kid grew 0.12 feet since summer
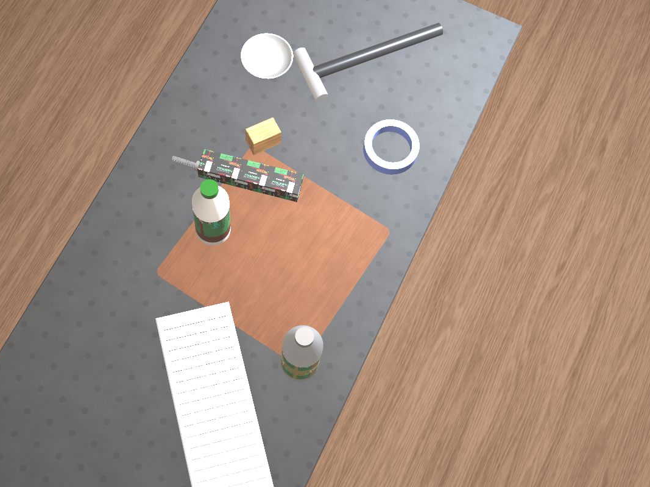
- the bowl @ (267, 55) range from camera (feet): 6.3
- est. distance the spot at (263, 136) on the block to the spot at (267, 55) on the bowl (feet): 0.7
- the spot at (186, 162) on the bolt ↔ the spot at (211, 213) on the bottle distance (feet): 0.7
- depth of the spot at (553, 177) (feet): 9.2
